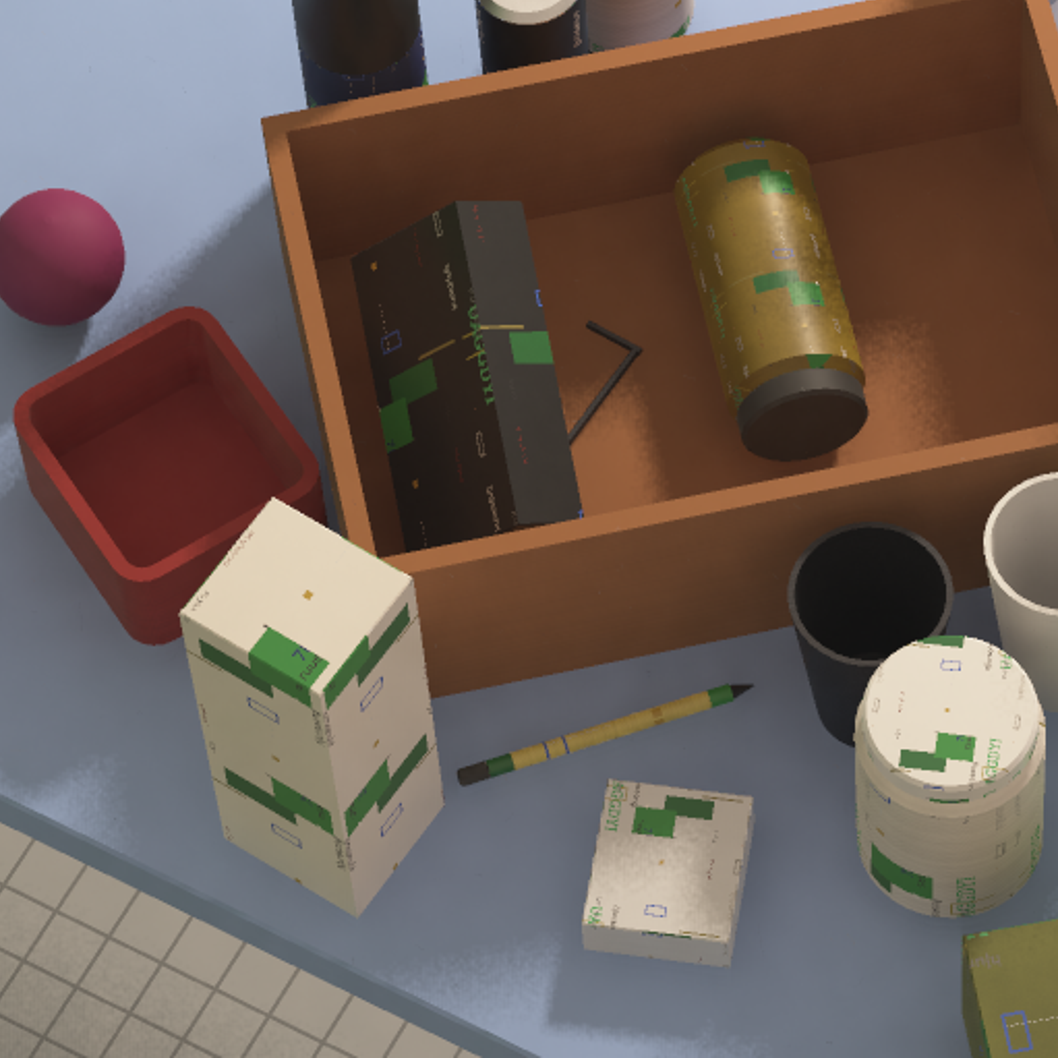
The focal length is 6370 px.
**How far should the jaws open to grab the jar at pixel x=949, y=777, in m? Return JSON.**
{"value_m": 0.08}

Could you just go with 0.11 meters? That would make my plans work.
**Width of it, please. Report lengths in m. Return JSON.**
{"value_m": 0.08}

